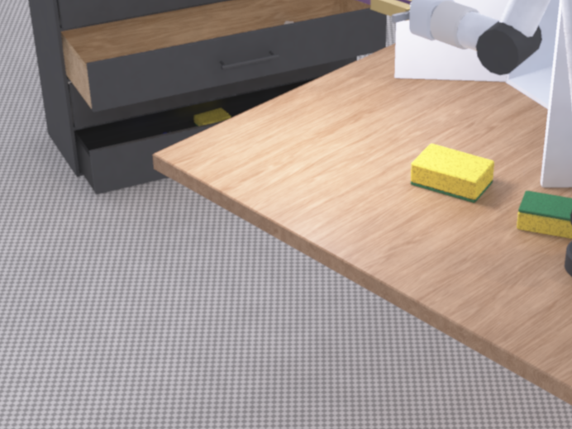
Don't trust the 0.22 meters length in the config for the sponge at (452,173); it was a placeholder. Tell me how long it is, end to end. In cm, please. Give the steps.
Distance from the camera ≈ 209.0 cm
Opposite edges: (413, 162), (490, 184)
Span in the image = √((490 - 413)² + (184 - 162)²) = 80 px
Focal length ≈ 1350 px
True span = distance from the camera · span in the image / focal length = 209.0 · 80 / 1350 = 12.4 cm
